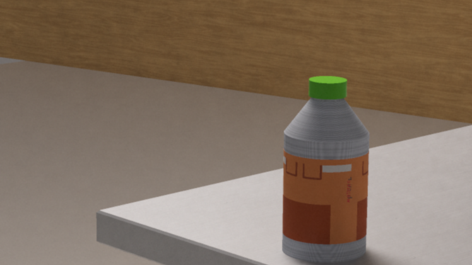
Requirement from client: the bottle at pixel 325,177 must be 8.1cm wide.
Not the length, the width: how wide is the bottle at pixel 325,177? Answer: approximately 6.7cm
